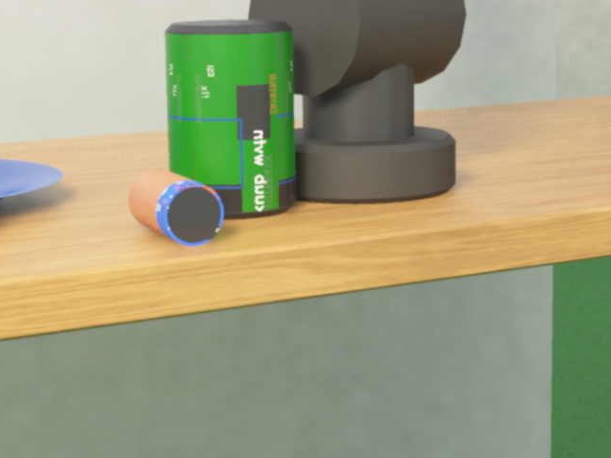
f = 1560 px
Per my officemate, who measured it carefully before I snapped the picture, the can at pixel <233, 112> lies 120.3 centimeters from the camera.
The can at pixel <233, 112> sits 120.3 centimeters from the camera.
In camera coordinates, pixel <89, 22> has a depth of 203 centimeters.
